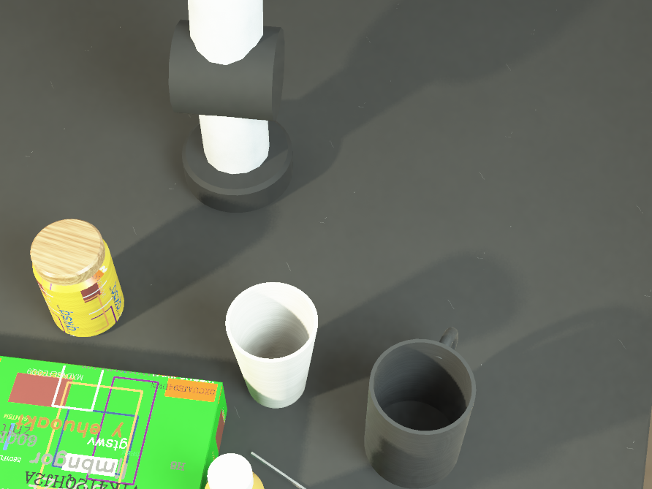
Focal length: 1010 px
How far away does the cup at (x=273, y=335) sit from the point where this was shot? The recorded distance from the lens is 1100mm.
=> It's 1100mm away.
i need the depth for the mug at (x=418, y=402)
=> The camera is 1101mm from the mug at (x=418, y=402).
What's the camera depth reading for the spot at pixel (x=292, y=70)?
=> That's 1389mm.
